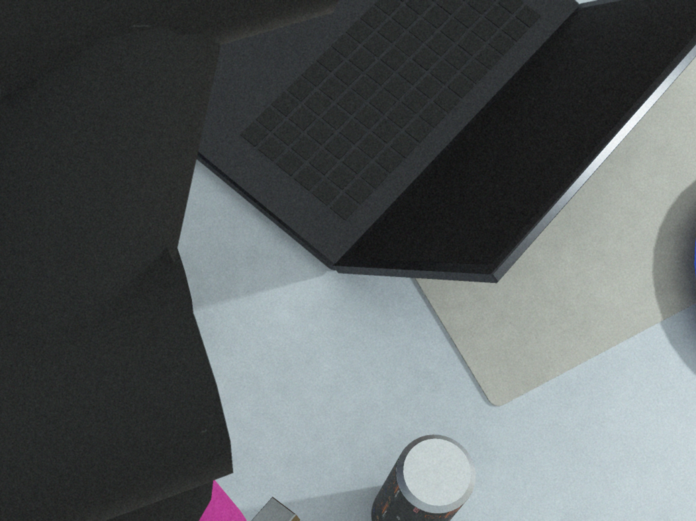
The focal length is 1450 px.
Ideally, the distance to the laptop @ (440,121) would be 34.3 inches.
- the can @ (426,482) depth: 37.3 inches
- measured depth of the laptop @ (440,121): 47 inches
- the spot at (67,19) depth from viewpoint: 15.7 inches
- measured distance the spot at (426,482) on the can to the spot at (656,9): 17.2 inches
